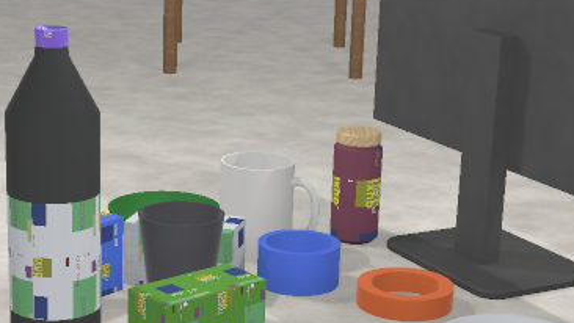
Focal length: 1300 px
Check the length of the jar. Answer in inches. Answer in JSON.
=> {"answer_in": 5.7}
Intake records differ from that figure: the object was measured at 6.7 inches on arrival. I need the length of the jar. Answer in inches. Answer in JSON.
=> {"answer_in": 6.7}
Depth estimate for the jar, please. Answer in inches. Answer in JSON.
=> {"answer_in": 73.1}
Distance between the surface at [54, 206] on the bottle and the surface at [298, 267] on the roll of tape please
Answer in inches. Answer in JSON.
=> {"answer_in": 15}
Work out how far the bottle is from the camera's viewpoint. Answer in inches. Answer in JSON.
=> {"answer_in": 55.2}
